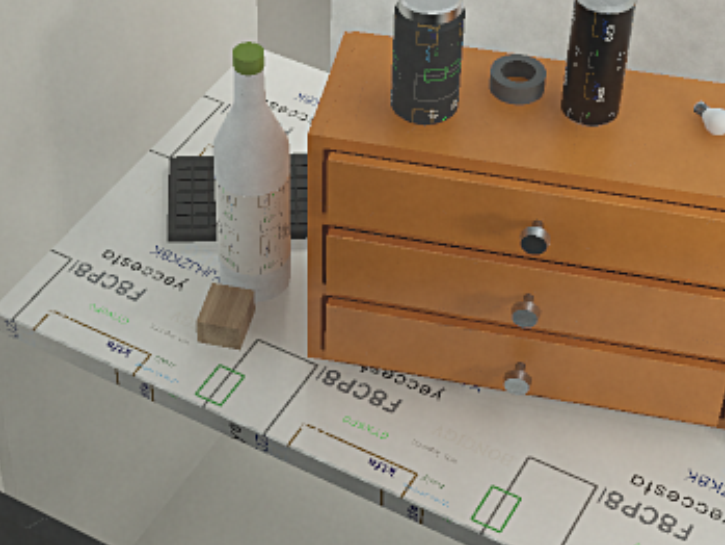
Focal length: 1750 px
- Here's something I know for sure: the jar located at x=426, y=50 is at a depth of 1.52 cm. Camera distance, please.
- It looks closer to 1.52 m, so I'd double-check that 1.52 cm.
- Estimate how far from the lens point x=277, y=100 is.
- 2.07 m.
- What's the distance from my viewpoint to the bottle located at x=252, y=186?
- 1.72 m.
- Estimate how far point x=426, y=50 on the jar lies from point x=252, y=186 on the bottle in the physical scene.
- 0.28 m.
